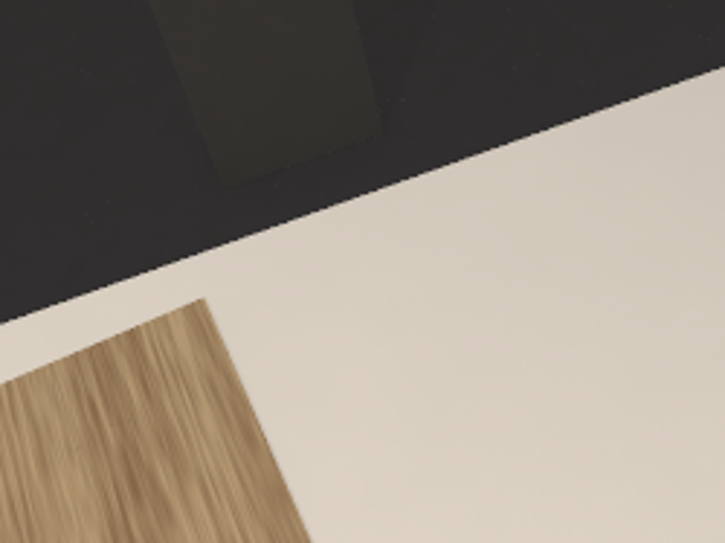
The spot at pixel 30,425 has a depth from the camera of 32.4 centimeters.
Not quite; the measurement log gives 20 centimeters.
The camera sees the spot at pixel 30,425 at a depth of 20 centimeters.
